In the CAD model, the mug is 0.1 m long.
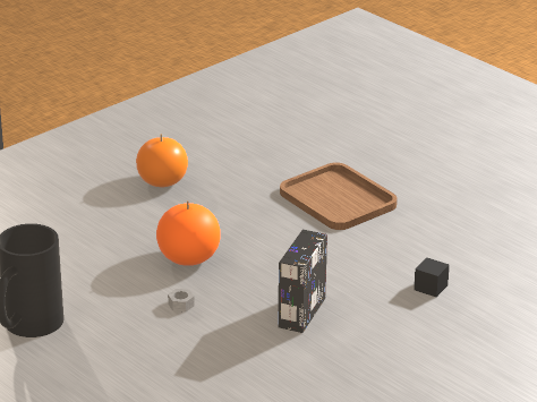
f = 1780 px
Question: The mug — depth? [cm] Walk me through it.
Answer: True size = 10.0 cm (from the question)
Edge pixels: (29, 223), (29, 336)
Apparent size = 336 - 223 = 113 px
Distance from the camera = focal length * true size / apparent size = 1780 * 10.0 / 113 = 157.5 cm
